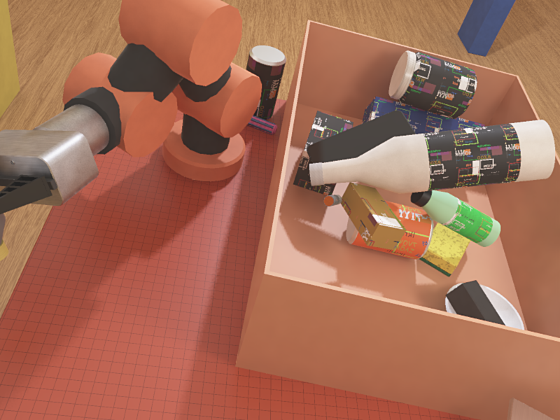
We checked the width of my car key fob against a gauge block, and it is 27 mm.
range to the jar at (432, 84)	846 mm
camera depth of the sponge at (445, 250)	769 mm
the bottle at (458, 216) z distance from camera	715 mm
